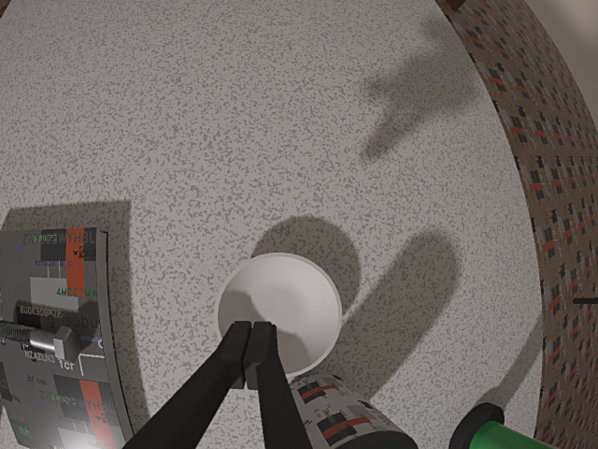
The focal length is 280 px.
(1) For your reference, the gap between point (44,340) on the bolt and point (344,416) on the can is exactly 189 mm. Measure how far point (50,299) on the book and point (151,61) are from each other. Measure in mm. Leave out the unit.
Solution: 213
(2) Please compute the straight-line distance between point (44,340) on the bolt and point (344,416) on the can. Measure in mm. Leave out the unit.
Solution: 189
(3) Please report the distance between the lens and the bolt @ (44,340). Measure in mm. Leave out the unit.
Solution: 115
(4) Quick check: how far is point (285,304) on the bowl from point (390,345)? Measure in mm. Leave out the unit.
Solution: 95
